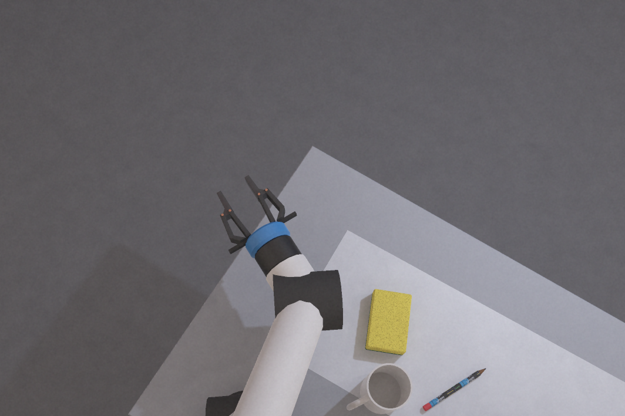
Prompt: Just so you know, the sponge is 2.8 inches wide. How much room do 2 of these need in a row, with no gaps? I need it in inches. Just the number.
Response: 5.6

